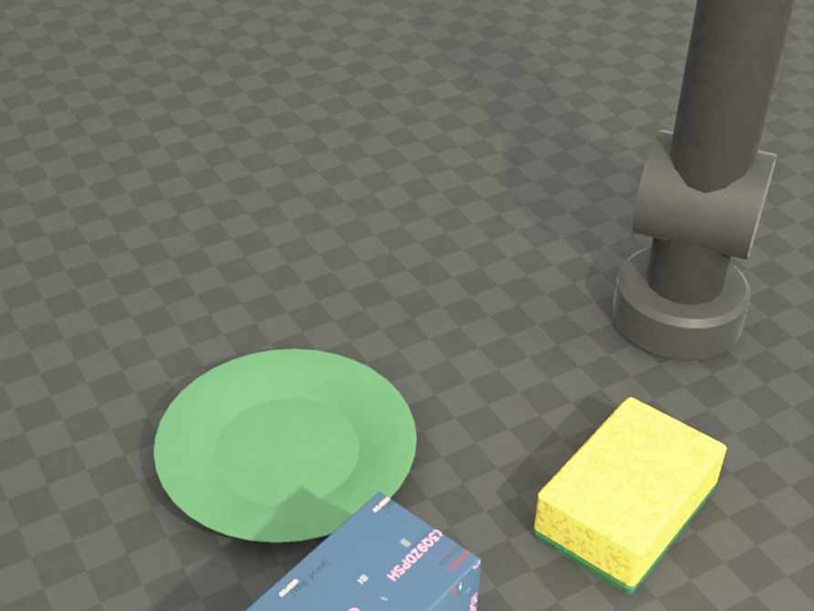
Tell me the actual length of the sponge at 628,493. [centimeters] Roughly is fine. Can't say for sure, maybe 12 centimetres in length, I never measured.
Roughly 10 centimetres.
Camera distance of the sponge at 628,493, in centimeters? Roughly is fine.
Roughly 61 centimetres from the viewpoint.
